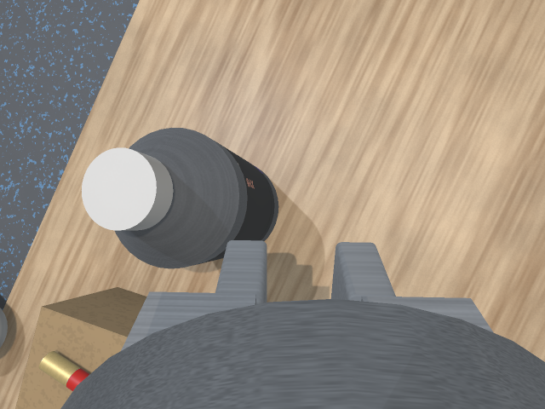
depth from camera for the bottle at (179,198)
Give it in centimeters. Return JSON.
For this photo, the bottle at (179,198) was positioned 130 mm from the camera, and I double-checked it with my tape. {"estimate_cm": 13}
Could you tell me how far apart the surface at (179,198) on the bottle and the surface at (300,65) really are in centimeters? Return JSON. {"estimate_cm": 13.4}
